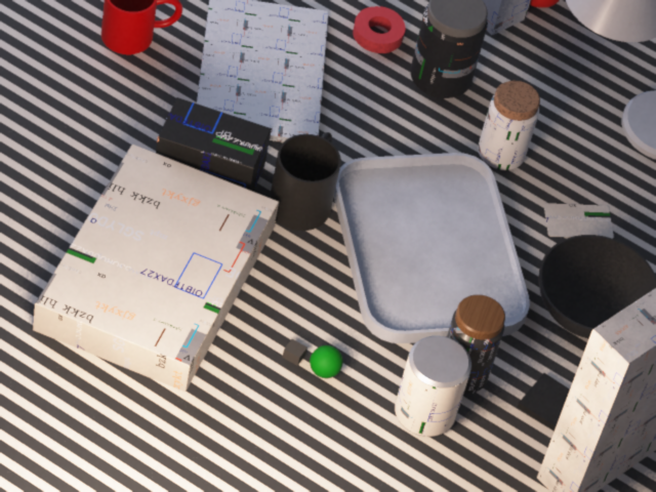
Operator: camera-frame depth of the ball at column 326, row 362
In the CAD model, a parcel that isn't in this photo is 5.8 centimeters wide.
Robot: Approximately 291 centimeters.
